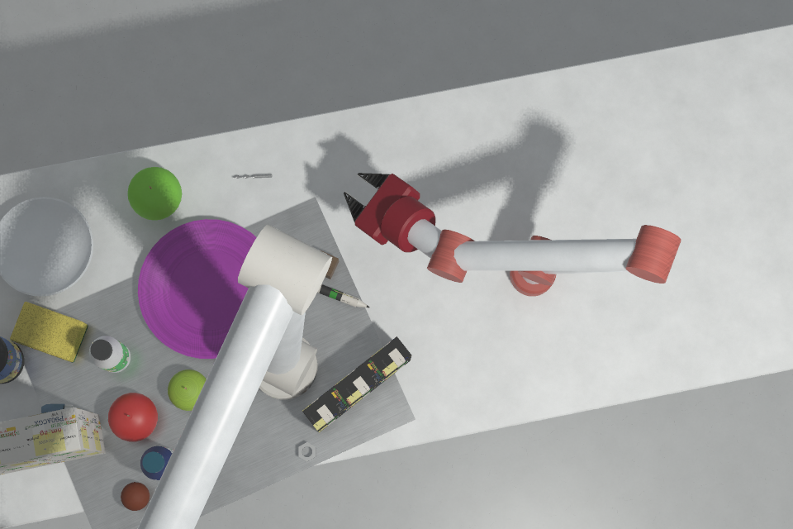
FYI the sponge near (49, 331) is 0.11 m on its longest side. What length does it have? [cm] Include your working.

Real size ≈ 11.0 cm (from the question)
So the length is 11.0 cm.
